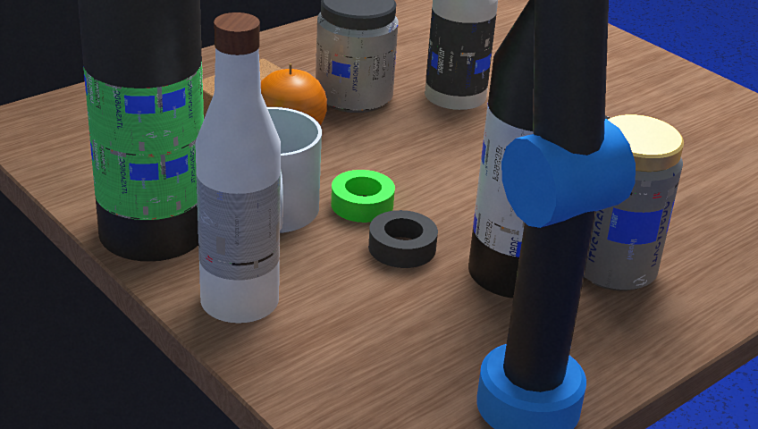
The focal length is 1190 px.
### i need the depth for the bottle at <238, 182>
Depth: 825 mm.

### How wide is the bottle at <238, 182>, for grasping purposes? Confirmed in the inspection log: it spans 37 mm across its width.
According to the information above, 37 mm.

